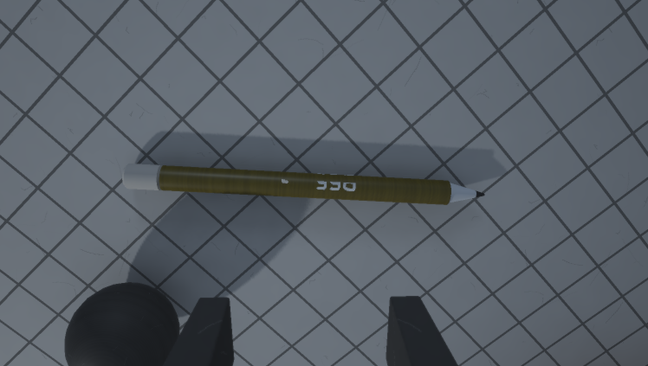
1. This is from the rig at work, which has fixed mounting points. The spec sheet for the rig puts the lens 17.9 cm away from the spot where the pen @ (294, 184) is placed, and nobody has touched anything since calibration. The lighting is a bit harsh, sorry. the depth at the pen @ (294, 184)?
17.9 cm
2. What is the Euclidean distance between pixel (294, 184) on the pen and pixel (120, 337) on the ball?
8.8 cm
